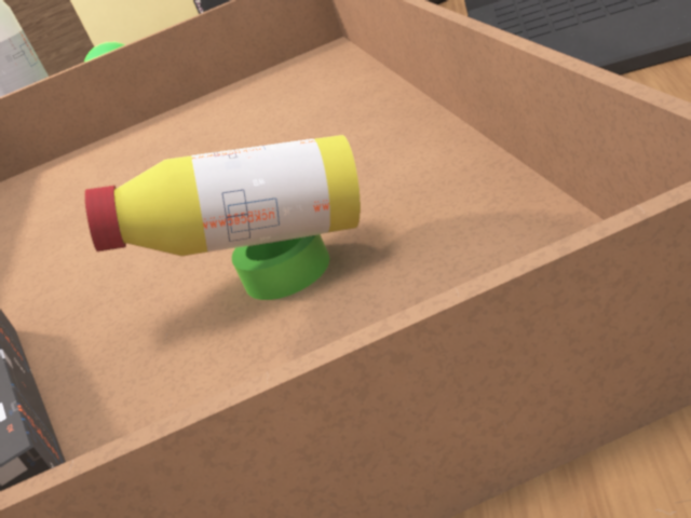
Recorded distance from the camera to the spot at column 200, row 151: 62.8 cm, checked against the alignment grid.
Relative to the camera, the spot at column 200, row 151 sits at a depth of 62.8 cm.
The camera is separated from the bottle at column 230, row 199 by 35.2 cm.
